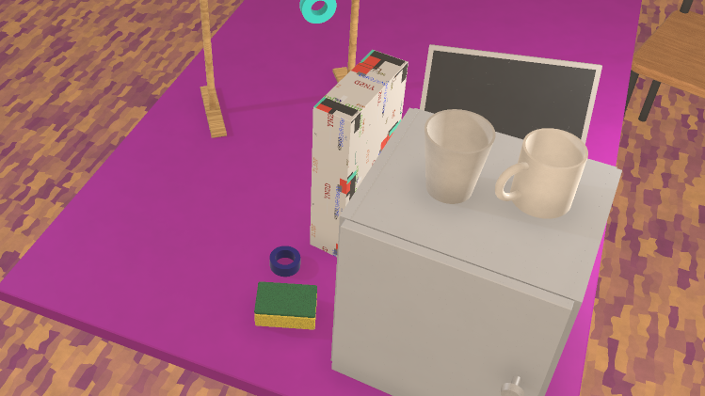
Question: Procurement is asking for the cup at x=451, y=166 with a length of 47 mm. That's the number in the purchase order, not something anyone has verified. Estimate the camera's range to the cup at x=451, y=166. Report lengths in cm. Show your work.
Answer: Actual size: about 11.3 cm
Edge pixels: (460, 109), (460, 202)
Size in the image = 202 - 109 = 93 px
Focal length: about 790 px
Distance from the camera = focal length * actual size / size in the image = 790 * 11.3 / 93 = 96.0 cm
